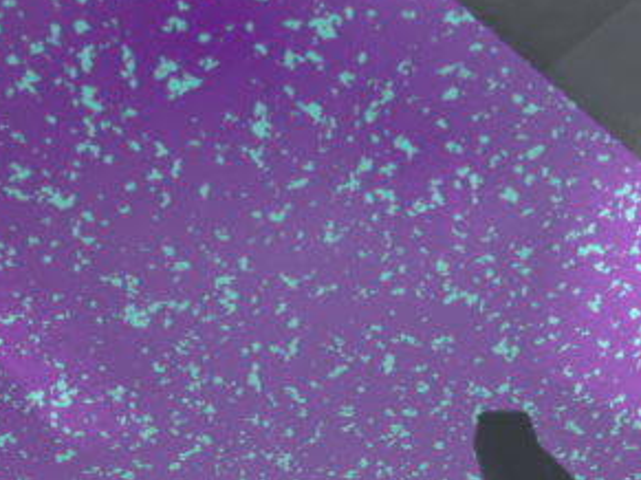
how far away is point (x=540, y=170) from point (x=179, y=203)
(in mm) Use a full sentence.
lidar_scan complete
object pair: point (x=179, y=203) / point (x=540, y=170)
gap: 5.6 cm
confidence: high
The distance from point (x=179, y=203) to point (x=540, y=170) is 56 millimeters.

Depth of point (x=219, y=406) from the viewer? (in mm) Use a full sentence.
Relative to the camera, point (x=219, y=406) sits at a depth of 176 millimeters.

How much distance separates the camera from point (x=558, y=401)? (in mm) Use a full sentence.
The camera is separated from point (x=558, y=401) by 179 millimeters.

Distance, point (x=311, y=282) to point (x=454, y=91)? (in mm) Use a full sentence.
The distance from point (x=311, y=282) to point (x=454, y=91) is 40 millimeters.

